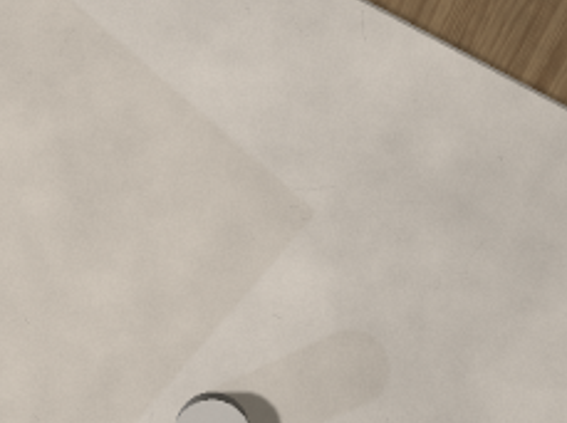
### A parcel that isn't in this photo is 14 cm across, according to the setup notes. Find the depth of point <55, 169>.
25.9 cm

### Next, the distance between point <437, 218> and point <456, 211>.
0.7 cm

